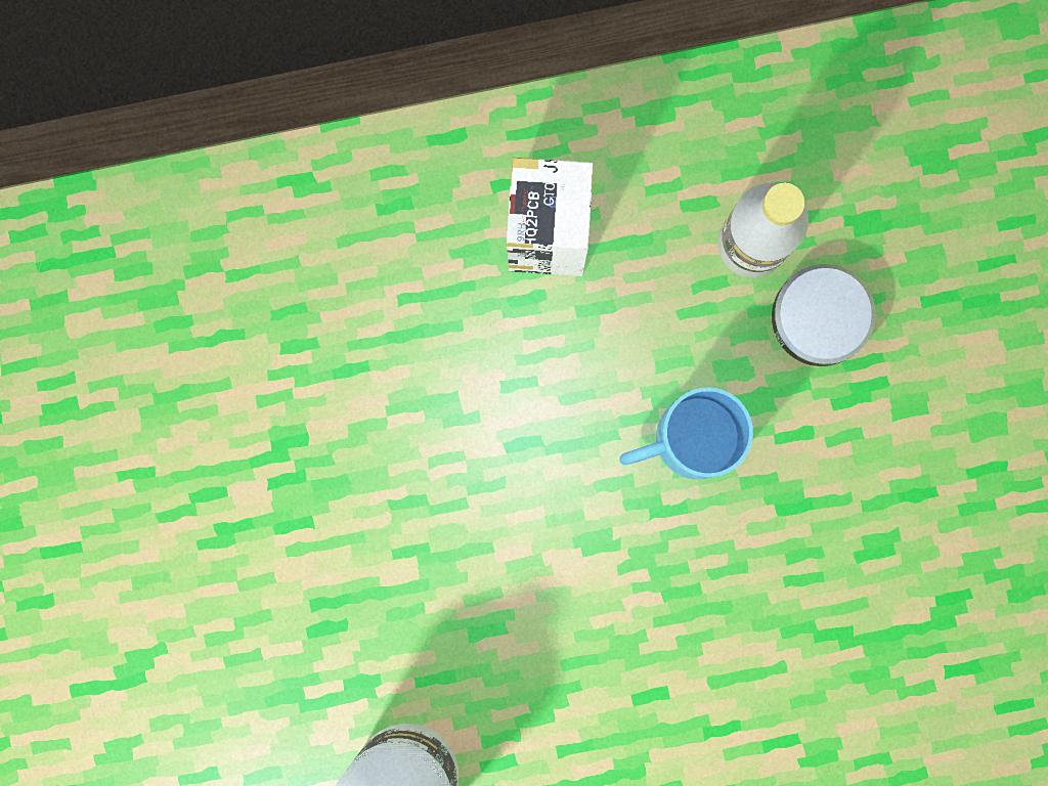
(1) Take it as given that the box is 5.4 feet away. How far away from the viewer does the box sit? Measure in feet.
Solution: 5.4 feet.
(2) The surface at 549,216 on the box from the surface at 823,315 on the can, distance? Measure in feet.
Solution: 0.9 feet.
